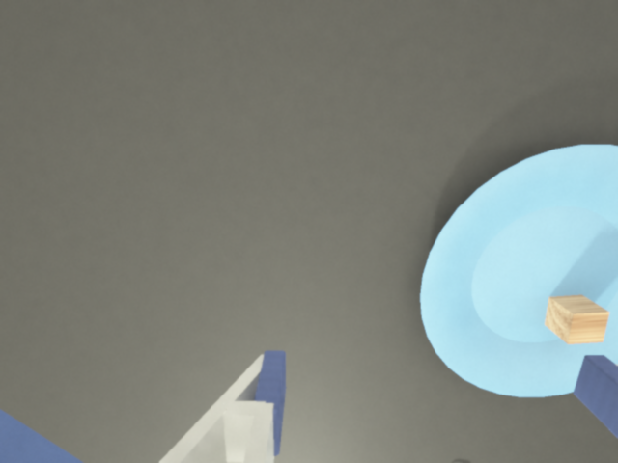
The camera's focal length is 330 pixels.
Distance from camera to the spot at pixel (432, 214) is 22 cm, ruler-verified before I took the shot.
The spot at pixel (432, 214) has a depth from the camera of 22 cm.
